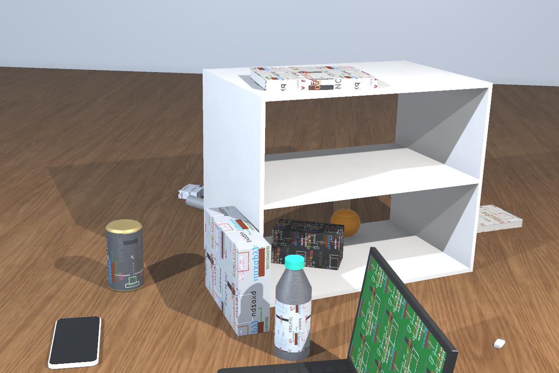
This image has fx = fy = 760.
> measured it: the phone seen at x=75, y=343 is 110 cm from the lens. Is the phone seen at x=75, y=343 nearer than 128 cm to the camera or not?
yes
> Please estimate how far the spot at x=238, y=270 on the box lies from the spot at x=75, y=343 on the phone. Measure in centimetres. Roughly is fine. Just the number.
26
